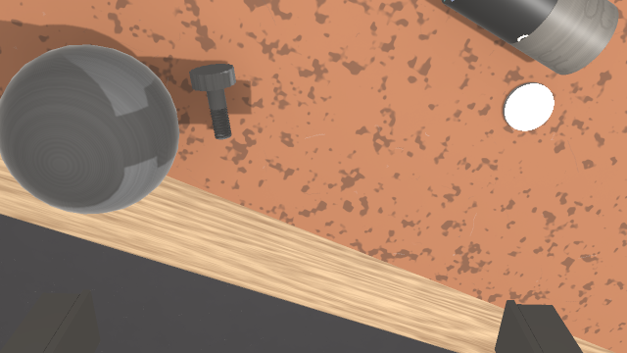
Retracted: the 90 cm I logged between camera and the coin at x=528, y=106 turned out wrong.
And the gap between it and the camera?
approximately 24.2 cm
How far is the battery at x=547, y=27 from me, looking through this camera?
approximately 19.6 cm
